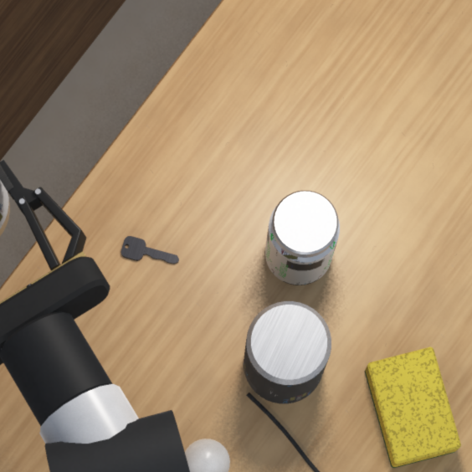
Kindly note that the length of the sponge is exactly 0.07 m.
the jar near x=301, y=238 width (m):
0.04
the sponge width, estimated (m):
0.05
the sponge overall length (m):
0.07
